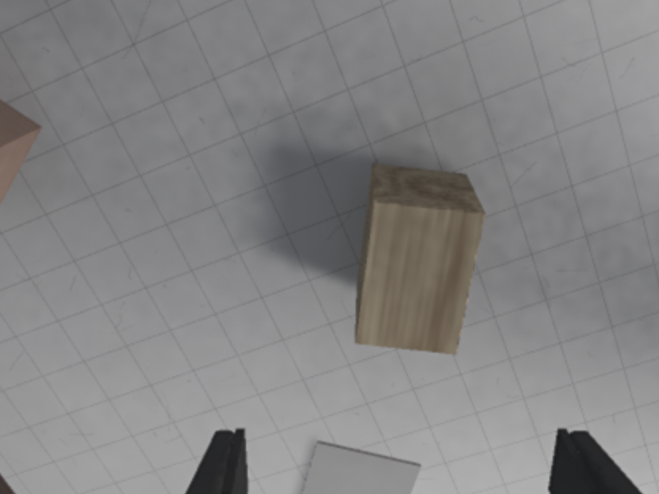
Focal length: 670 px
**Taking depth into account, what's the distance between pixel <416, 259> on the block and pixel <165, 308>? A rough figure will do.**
11 centimeters

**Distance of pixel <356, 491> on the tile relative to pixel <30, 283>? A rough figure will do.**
16 centimeters

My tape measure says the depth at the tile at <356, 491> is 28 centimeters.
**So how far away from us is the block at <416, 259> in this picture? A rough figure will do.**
20 centimeters

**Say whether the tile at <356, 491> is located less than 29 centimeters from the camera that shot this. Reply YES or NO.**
YES

